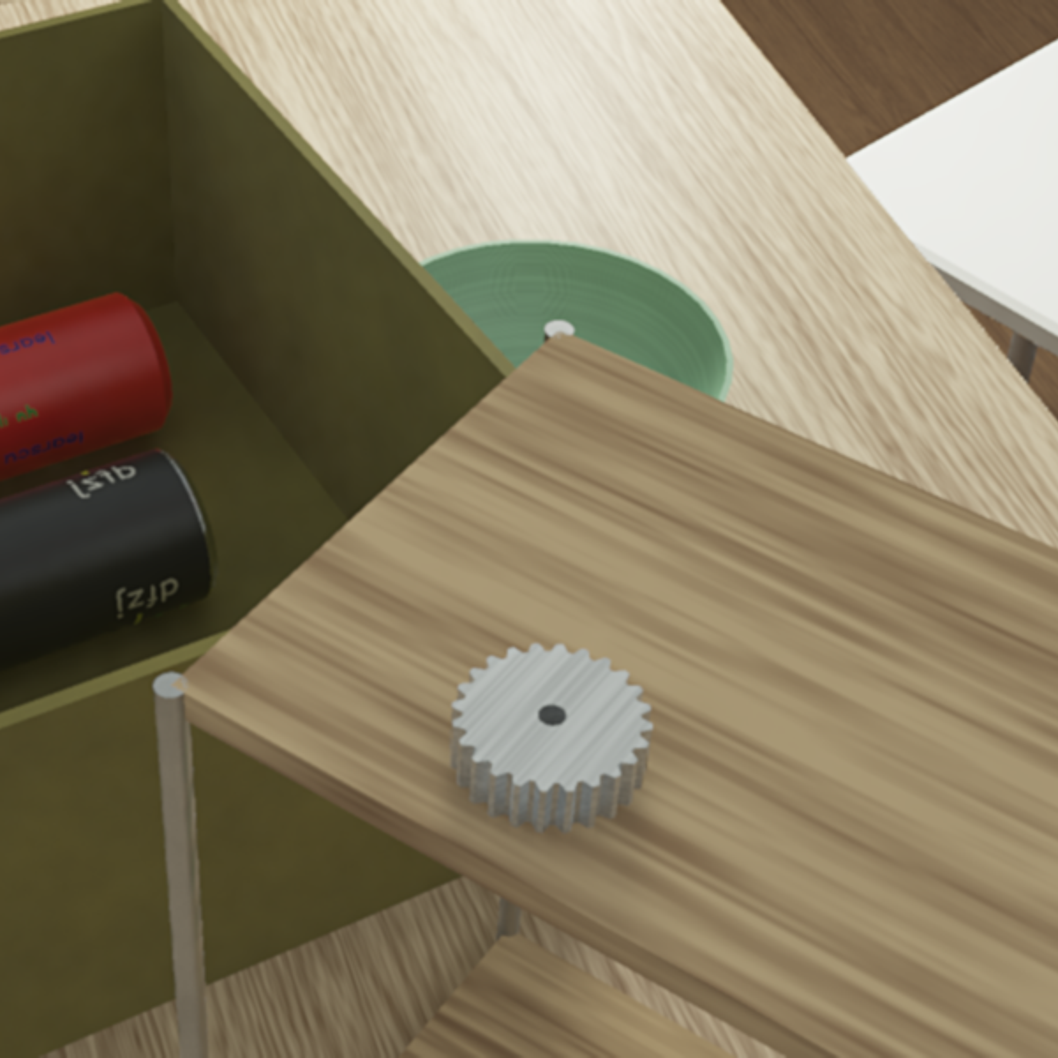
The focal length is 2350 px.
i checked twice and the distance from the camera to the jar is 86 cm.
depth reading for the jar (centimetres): 86
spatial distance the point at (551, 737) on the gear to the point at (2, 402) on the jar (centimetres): 44.5
